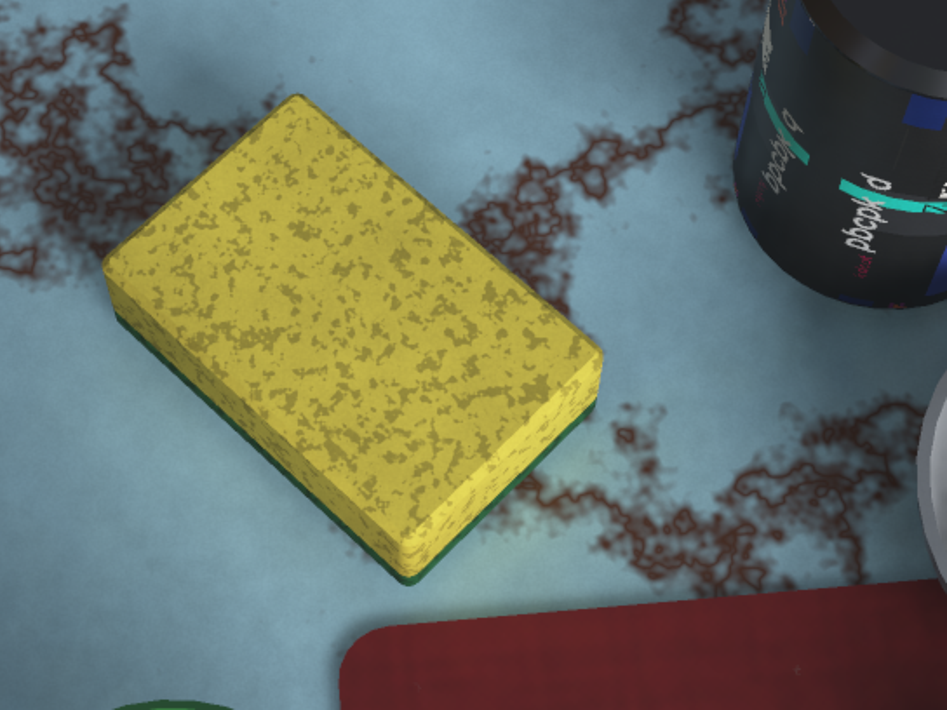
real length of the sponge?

4.2 inches

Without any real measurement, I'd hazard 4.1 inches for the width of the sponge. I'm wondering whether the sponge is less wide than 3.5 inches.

yes

